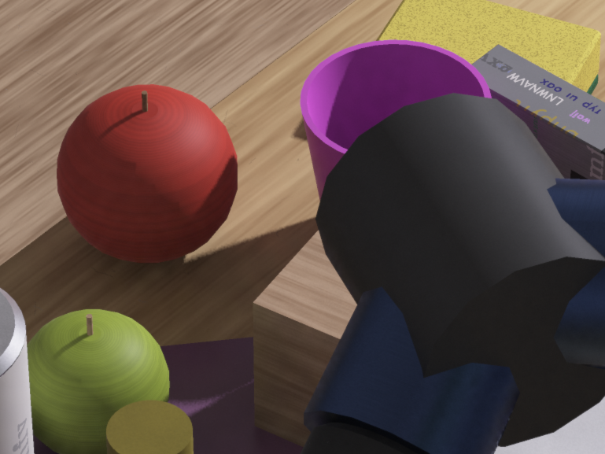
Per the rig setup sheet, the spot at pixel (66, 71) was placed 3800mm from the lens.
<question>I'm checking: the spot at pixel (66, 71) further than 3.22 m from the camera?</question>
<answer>Yes</answer>
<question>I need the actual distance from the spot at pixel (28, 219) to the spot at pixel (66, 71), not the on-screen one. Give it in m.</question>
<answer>About 0.21 m</answer>
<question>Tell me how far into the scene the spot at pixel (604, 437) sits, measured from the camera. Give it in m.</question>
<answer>About 2.11 m</answer>
